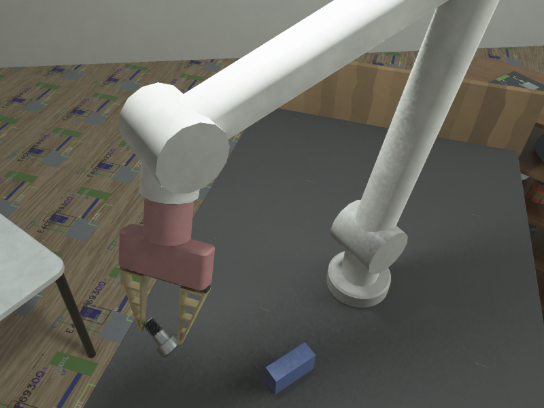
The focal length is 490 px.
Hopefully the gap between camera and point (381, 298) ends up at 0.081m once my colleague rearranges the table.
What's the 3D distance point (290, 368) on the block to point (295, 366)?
The vector from point (290, 368) on the block to point (295, 366) has a length of 0.009m.
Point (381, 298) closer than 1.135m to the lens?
yes
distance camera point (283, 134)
The distance from the camera to point (283, 134) is 1.333m.
